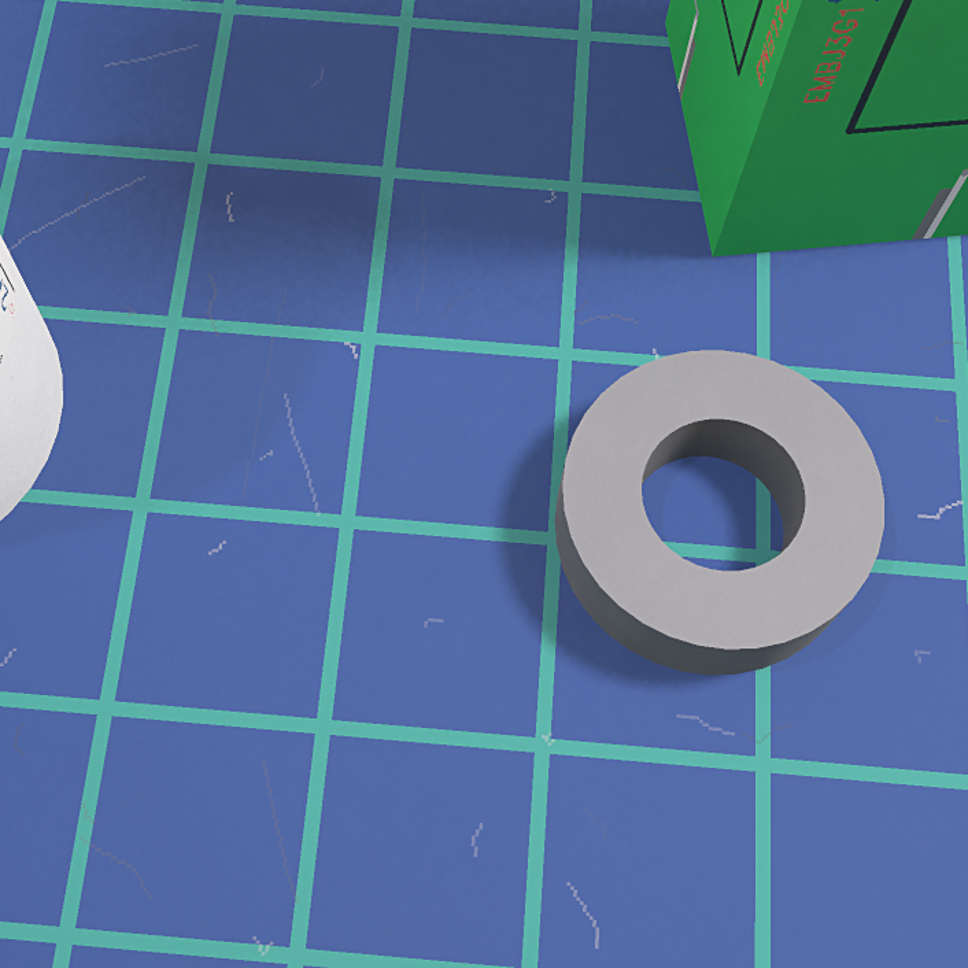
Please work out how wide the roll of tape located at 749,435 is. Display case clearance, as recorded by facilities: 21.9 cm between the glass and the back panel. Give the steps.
Depth ≈ 28.3 cm
Edges: (565, 465), (874, 562)
Apparent size = √((874 - 565)² + (562 - 465)²) = 324 px
Focal length ≈ 1460 px
Physical size = depth × apparent size / focal length = 28.3 × 324 / 1460 = 6.3 cm
